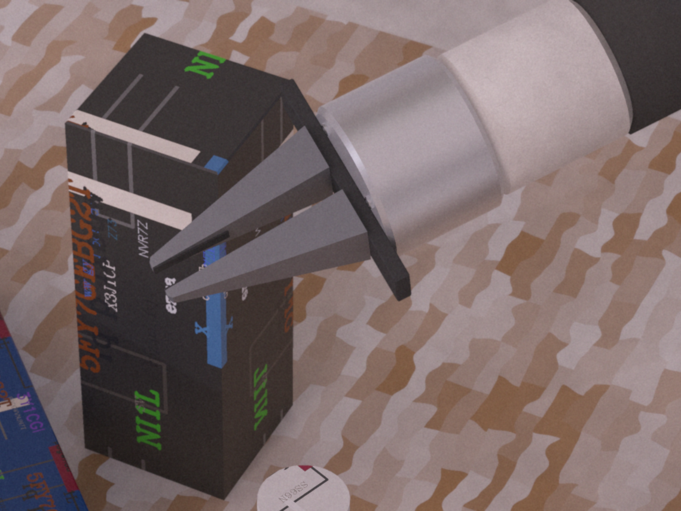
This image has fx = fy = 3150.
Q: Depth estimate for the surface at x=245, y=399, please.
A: about 1.31 m
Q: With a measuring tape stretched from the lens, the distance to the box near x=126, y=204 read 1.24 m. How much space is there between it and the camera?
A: 1.24 m
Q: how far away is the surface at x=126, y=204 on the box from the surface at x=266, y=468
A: about 0.16 m
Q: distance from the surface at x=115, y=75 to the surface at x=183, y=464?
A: about 0.18 m
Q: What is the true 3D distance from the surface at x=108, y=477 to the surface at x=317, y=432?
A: about 0.09 m
